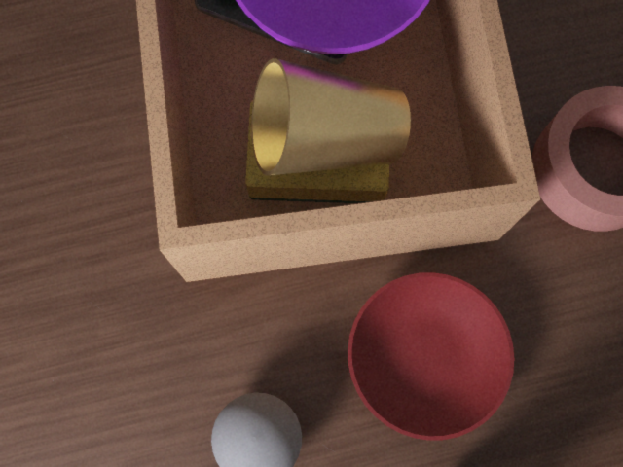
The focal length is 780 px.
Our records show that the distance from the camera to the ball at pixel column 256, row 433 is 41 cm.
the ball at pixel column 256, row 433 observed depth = 41 cm.
